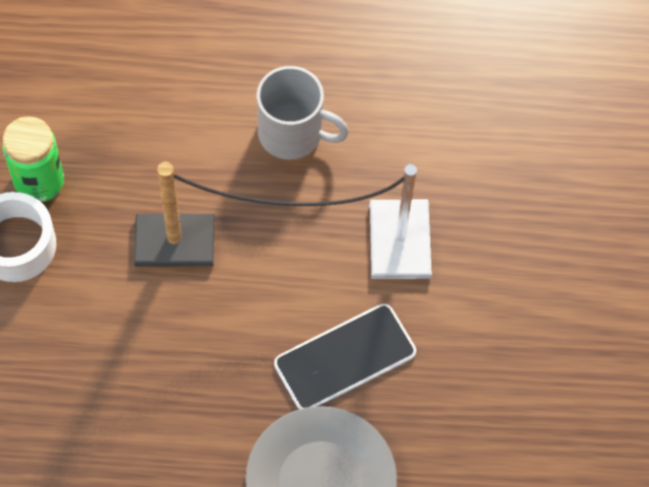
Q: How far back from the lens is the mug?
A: 2.16 metres
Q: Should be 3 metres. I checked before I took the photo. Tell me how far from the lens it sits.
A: 3 metres
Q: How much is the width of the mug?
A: 0.12 metres
